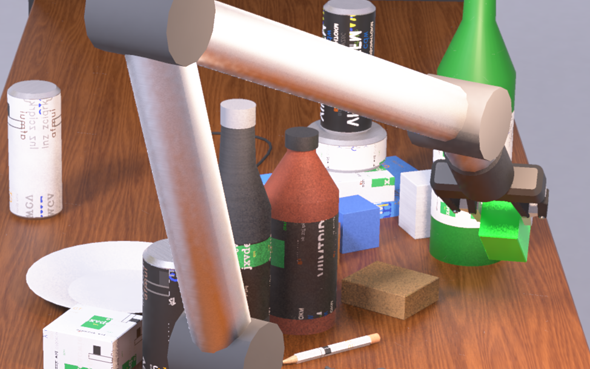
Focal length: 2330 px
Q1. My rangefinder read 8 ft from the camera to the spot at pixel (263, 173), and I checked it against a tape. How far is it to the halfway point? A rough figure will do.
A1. 4 ft

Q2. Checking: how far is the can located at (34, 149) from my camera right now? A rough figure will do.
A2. about 7 ft

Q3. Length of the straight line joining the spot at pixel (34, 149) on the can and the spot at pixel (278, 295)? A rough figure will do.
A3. about 1 ft

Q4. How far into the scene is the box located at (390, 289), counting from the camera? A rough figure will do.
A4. about 7 ft

